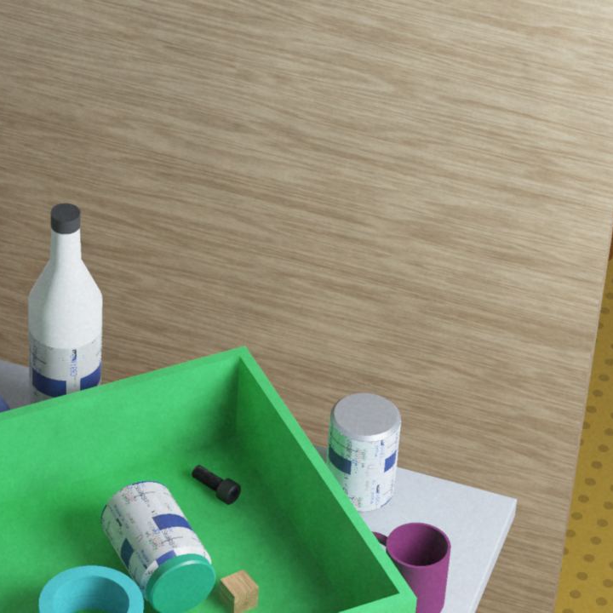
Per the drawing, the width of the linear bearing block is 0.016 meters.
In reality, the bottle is 0.07 meters wide.
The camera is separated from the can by 3.16 meters.
